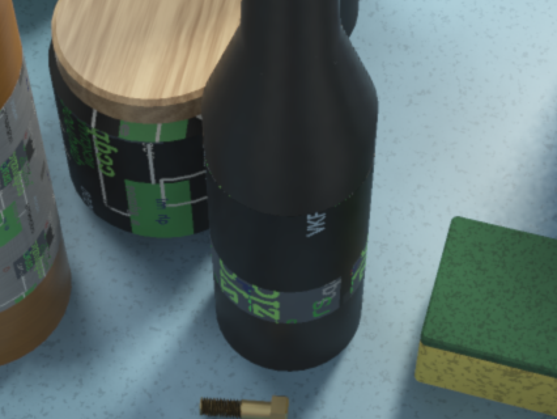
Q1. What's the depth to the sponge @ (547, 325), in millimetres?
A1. 609 millimeters

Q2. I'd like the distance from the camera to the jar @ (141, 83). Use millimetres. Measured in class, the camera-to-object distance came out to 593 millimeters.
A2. 593 millimeters

